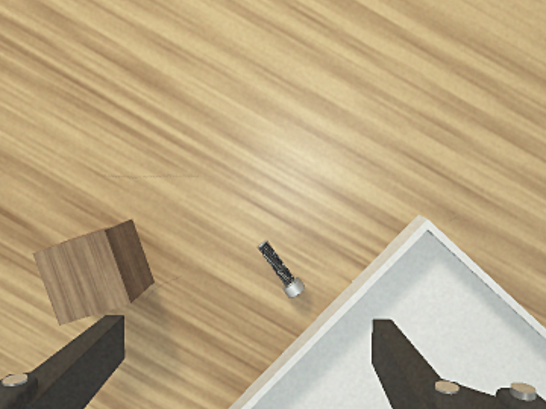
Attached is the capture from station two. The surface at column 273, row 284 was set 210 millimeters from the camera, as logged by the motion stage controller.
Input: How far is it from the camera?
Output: 210 millimeters
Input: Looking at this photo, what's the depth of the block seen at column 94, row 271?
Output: ~182 millimeters
